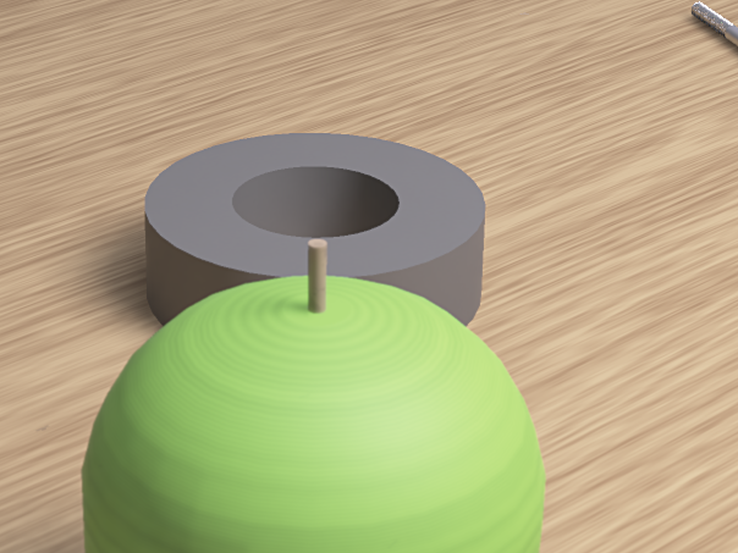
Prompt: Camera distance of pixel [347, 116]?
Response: 0.534 m.

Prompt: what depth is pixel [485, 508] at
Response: 0.311 m.

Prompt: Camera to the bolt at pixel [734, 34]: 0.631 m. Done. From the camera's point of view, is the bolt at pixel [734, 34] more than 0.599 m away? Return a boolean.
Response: True

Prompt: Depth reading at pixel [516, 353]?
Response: 0.479 m.

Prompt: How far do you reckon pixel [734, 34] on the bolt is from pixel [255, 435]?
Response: 0.33 m.

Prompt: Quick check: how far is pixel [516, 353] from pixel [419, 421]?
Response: 0.142 m.

